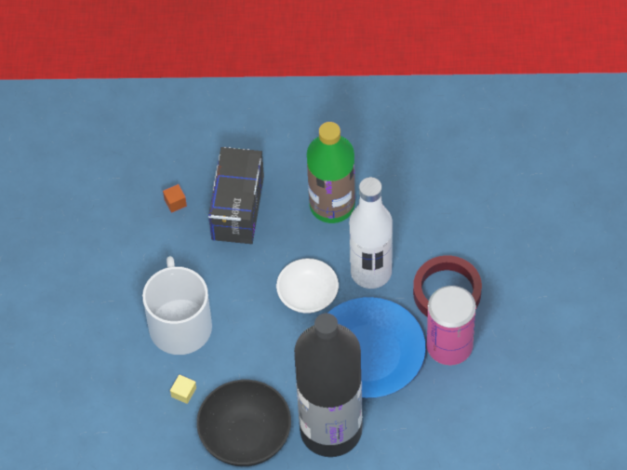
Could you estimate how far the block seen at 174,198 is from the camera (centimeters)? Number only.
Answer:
340
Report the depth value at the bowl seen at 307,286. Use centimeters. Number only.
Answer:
335
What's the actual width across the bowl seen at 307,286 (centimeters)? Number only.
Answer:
9
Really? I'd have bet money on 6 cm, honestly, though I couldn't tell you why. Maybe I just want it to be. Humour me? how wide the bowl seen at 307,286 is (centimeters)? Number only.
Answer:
9
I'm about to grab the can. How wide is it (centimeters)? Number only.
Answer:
6
